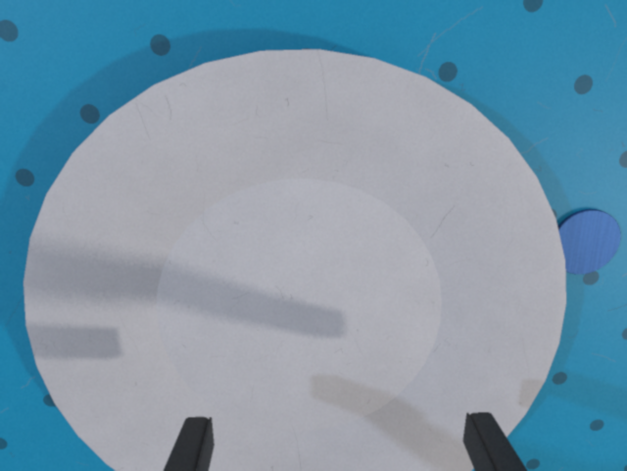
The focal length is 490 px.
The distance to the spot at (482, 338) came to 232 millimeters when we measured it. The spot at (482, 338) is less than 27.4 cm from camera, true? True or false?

True.

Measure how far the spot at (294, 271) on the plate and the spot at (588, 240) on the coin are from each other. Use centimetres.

~13.8 cm.

